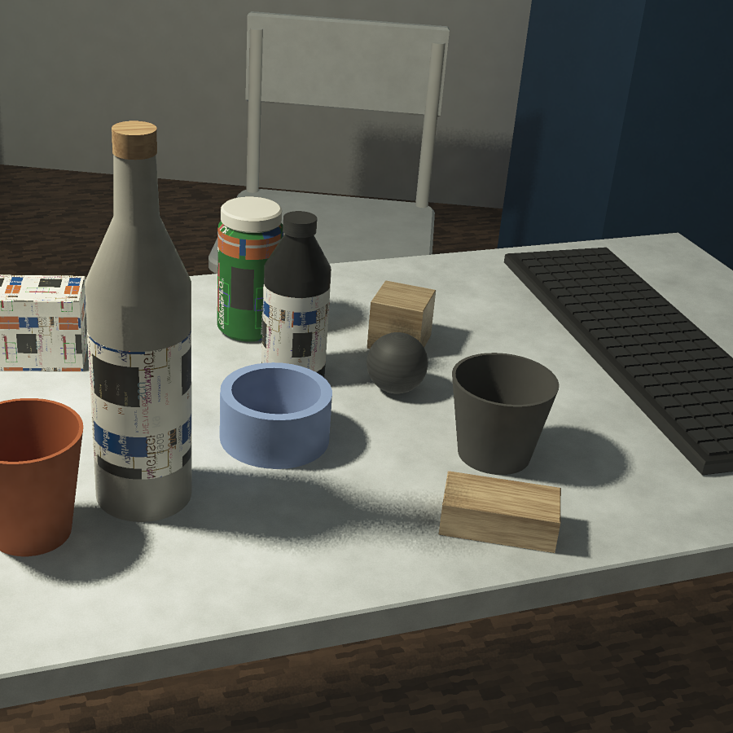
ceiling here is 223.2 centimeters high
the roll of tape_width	9.2 centimeters
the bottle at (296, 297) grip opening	5.8 centimeters
